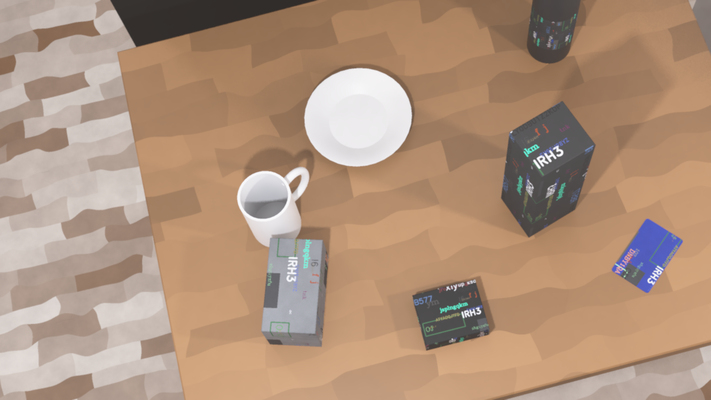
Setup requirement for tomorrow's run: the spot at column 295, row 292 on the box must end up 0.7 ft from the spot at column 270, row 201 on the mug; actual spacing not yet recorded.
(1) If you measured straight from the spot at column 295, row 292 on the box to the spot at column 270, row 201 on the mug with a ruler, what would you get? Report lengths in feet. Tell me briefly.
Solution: Roughly 0.5 ft.
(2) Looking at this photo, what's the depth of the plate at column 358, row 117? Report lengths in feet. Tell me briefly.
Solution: Roughly 4.9 ft from the viewpoint.
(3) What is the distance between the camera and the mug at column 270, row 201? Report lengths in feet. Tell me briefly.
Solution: Somewhere near 4.8 ft.
